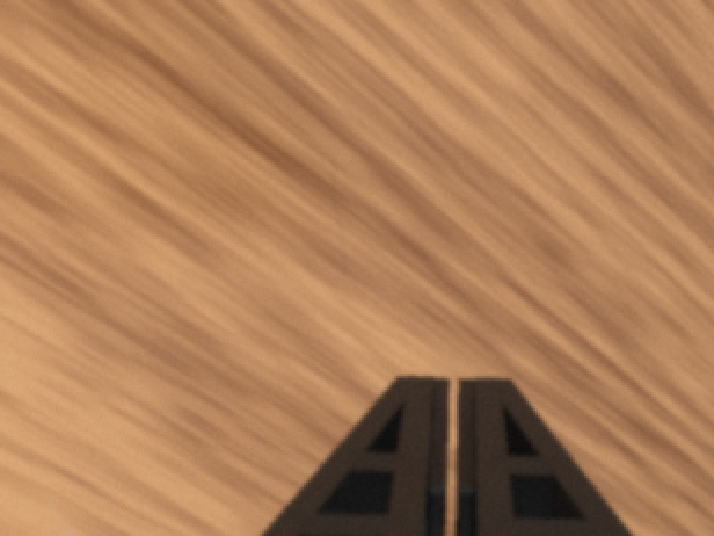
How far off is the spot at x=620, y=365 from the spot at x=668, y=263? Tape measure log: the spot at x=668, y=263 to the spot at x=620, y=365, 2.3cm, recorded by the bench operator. 2.3cm
